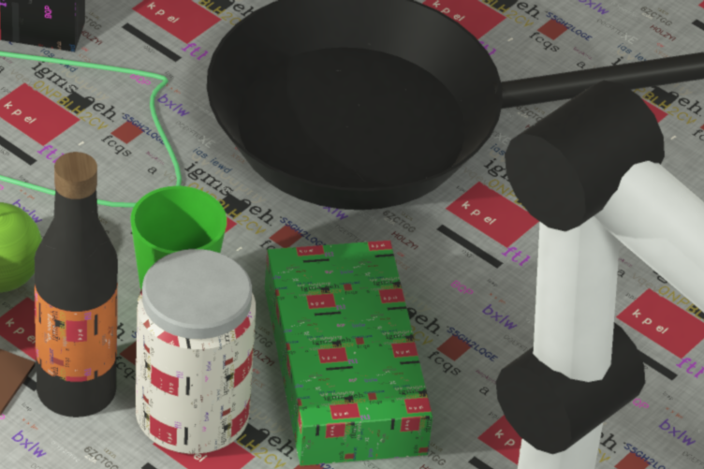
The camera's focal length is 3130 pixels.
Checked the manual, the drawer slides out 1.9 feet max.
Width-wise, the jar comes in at 0.3 feet.
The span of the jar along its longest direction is 0.5 feet.
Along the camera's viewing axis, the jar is 7.3 feet out.
